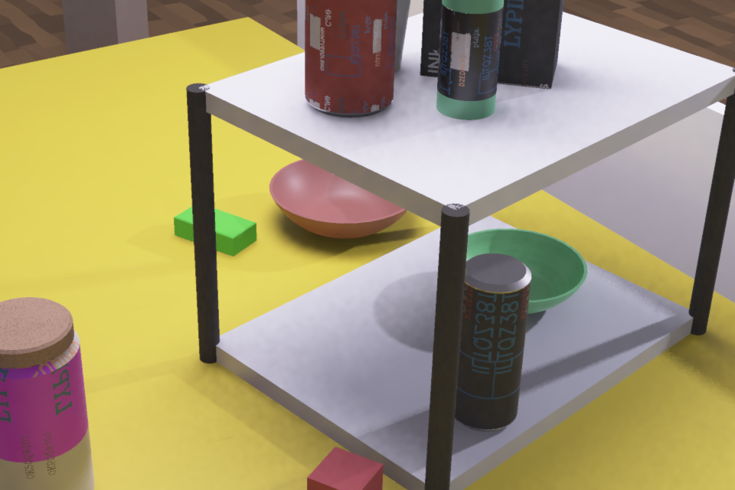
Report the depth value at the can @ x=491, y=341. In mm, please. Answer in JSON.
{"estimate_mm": 953}
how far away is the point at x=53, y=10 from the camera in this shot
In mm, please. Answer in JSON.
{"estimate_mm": 3802}
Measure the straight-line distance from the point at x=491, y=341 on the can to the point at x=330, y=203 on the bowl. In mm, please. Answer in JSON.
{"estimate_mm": 428}
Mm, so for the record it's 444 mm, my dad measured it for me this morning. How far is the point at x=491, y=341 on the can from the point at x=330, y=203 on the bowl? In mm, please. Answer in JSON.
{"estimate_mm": 444}
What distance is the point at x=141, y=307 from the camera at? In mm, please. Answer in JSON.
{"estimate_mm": 1215}
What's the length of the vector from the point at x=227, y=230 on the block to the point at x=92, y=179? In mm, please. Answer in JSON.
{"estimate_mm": 224}
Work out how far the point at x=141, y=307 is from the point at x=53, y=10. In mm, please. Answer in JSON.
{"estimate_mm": 2931}
